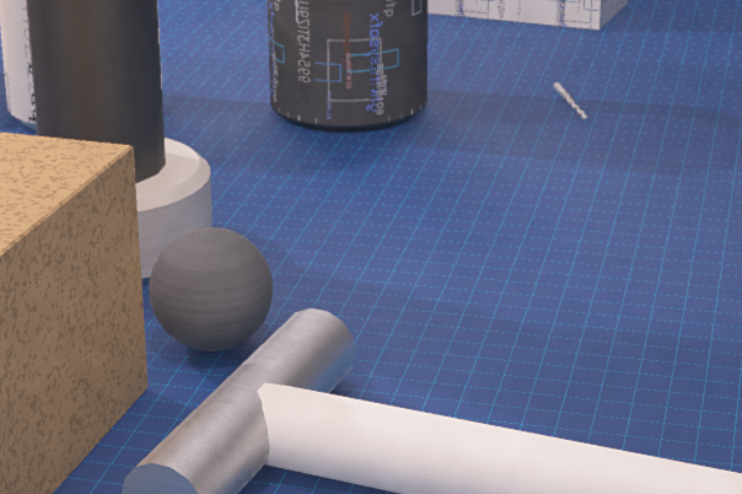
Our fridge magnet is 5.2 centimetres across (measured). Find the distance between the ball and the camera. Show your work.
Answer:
Real size ≈ 4.1 cm
Opposite edges: (150, 289), (272, 289)
Apparent size = 272 - 150 = 122 px
Focal length ≈ 1820 px
Distance from the camera = focal length × real size / apparent size = 1820 × 4.1 / 122 = 61.2 cm
